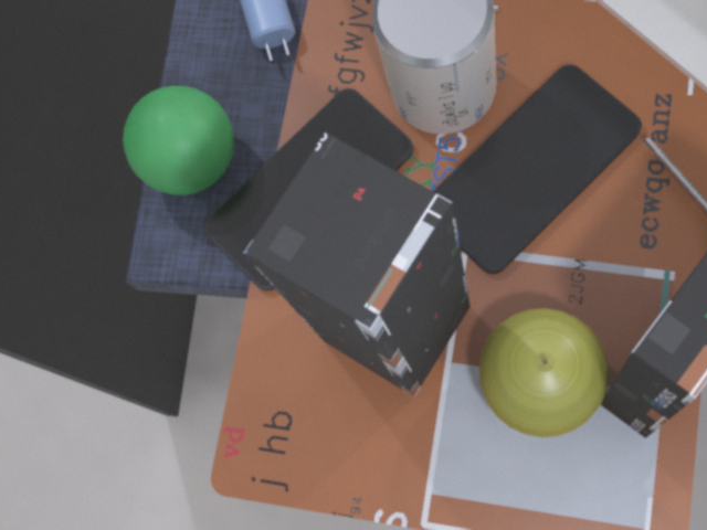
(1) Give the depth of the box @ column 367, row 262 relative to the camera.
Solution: 18.3 inches
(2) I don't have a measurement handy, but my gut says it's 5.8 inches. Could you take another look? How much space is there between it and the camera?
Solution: 18.3 inches
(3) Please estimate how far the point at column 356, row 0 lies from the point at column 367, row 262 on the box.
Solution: 13.3 inches
